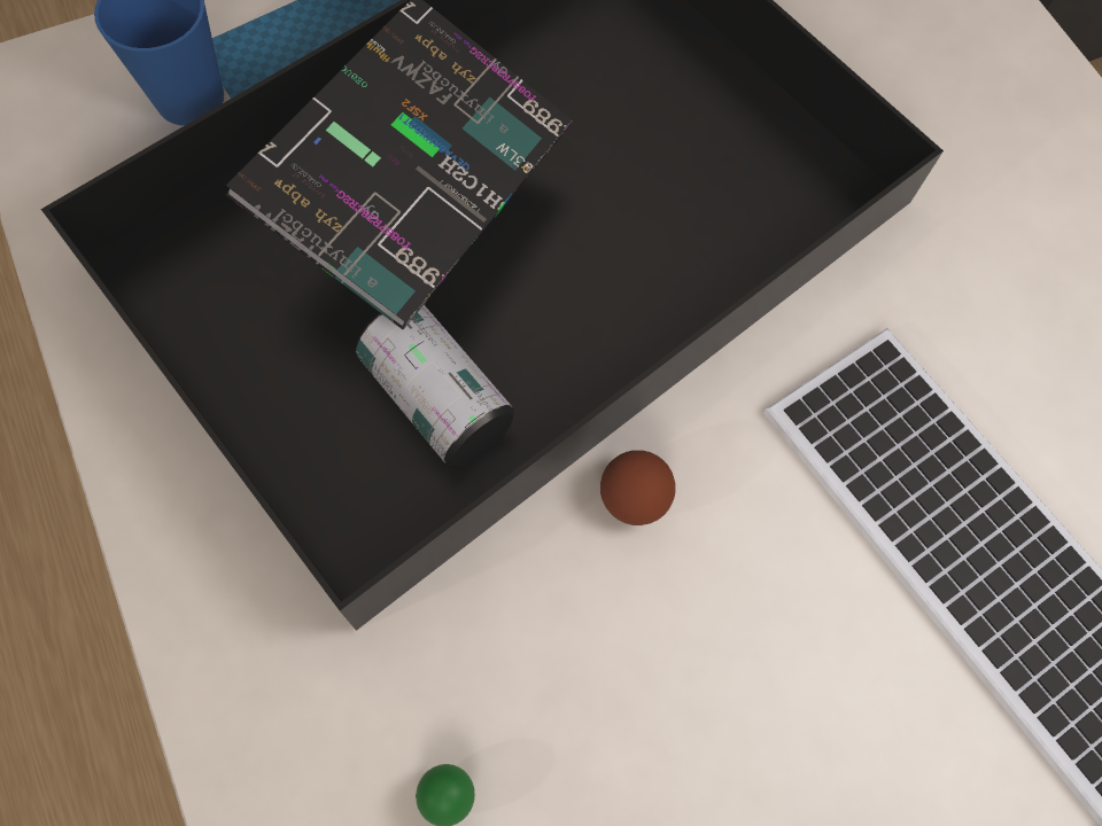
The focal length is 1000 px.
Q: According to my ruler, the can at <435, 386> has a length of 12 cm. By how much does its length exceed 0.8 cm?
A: 11.2 cm.
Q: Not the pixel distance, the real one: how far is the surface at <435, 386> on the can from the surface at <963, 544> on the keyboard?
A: 38.1 cm.
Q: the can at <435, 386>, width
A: 5.8 cm.
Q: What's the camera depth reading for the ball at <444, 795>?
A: 60.5 cm.
